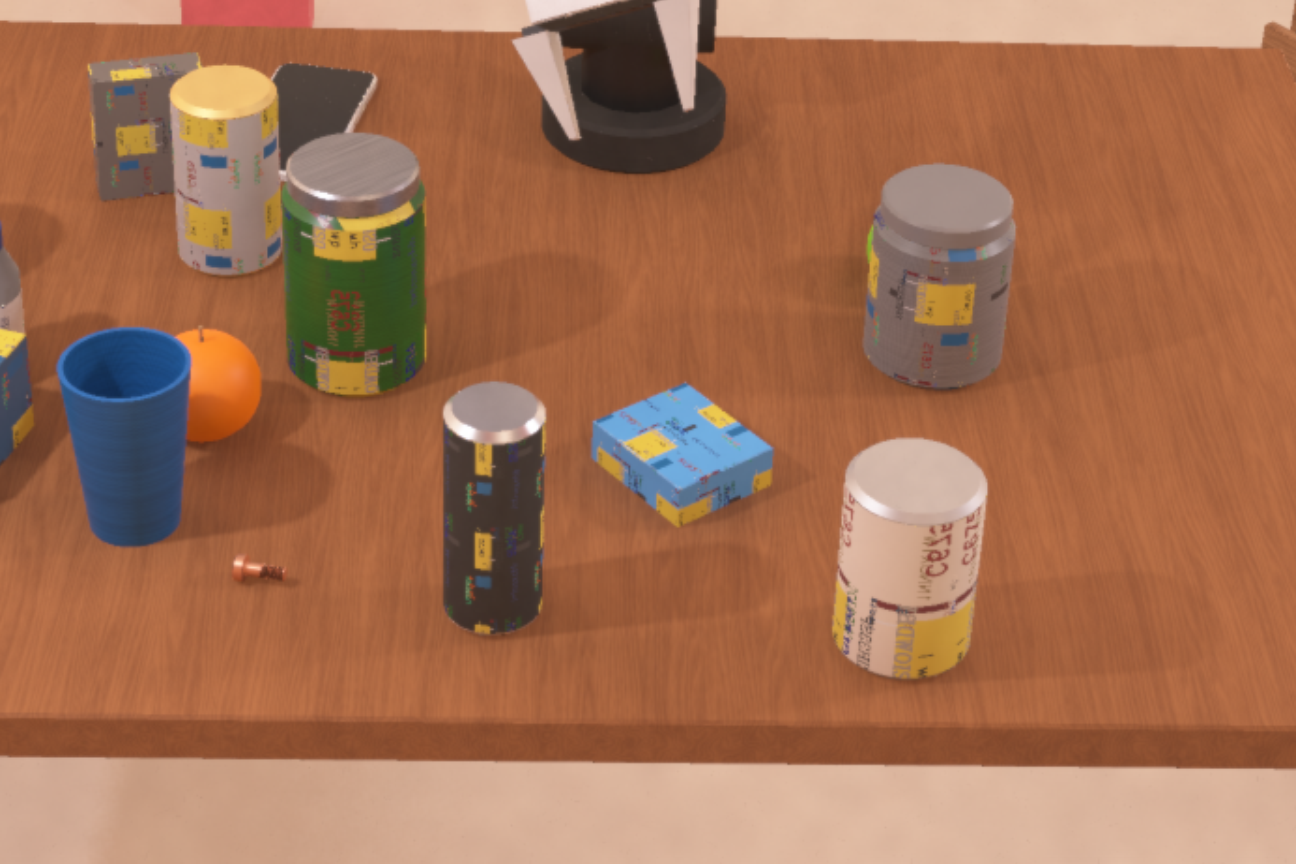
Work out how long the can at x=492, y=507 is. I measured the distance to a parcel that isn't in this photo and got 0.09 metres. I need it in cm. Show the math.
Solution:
Depth ≈ 155.1 cm
Edges: (494, 382), (494, 634)
Apparent span = 634 − 382 = 252 px
Focal length ≈ 2950 px
True span = depth × apparent span ÷ focal length = 155.1 × 252 ÷ 2950 = 13.2 cm
